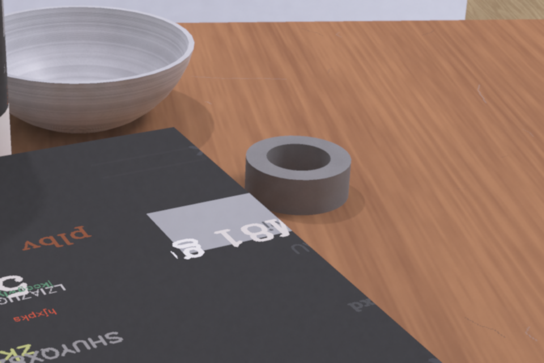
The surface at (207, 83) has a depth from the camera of 74.1 cm.
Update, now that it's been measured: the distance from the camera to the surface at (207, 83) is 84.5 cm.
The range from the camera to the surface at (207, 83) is 84.5 cm.
